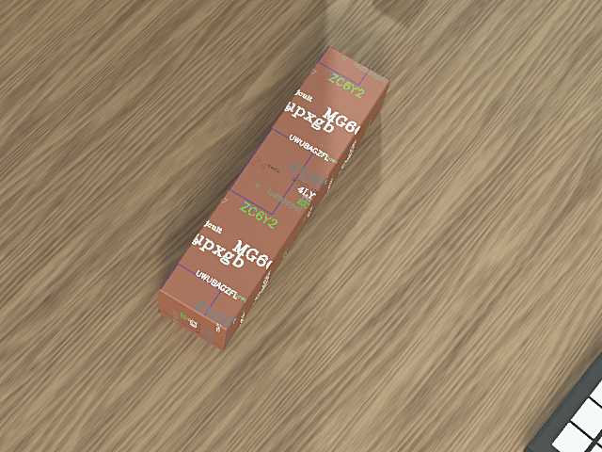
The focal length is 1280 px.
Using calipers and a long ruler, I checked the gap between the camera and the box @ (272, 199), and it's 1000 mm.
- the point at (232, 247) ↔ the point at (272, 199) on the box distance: 52 mm
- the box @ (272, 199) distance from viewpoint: 1000 mm
